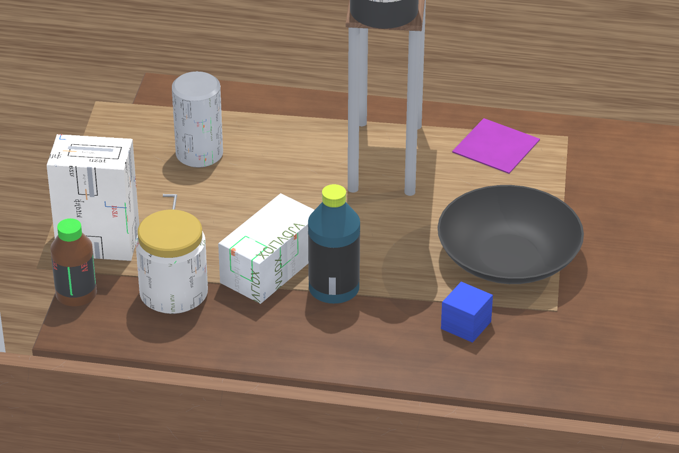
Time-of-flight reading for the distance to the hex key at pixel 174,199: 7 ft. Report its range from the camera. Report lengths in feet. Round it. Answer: 7 ft
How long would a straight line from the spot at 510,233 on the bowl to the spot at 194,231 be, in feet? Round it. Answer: Approximately 1 ft
